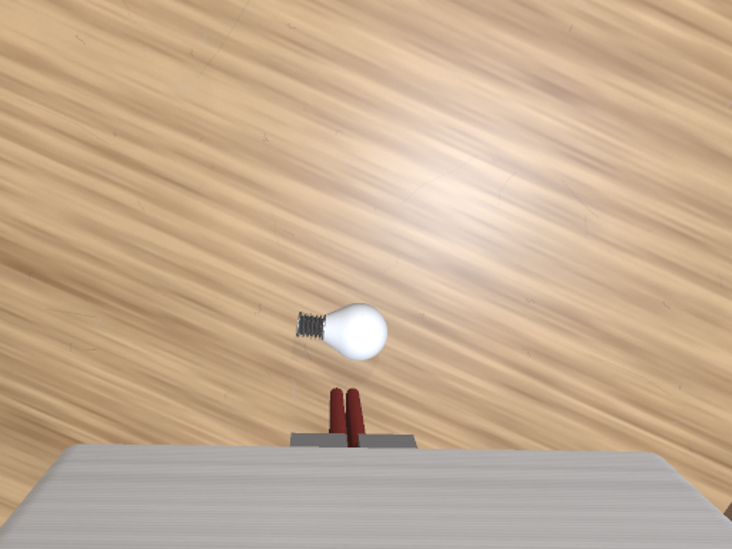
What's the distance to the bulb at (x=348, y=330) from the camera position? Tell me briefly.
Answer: Looks like 209 millimeters.
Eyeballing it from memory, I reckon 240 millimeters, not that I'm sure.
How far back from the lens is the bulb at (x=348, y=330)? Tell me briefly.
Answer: Roughly 209 millimeters.
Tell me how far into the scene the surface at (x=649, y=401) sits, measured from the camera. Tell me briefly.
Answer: It's roughly 246 millimeters from the lens.
